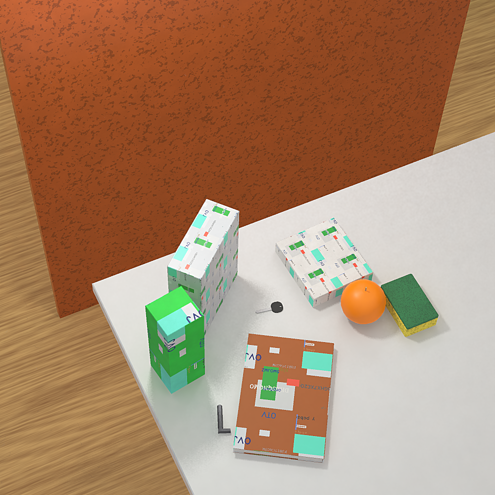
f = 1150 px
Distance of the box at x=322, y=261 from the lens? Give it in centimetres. 214 cm
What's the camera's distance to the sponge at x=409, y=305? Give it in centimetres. 208 cm
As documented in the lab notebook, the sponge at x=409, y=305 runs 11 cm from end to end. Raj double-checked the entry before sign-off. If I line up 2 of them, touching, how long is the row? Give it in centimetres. 22 cm
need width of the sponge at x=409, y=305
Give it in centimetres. 8 cm
